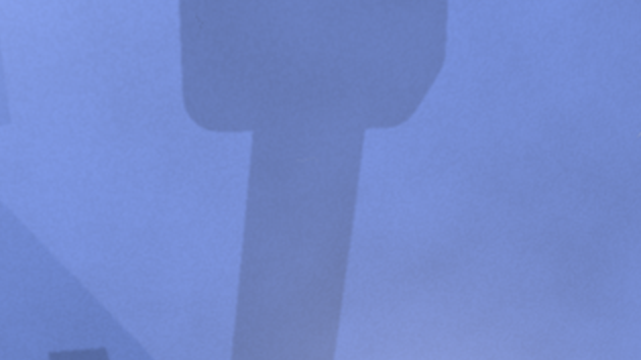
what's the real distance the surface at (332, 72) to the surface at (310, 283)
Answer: 4.2cm
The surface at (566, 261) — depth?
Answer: 18.2cm
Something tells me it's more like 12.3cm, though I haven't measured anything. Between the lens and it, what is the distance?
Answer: 18.2cm
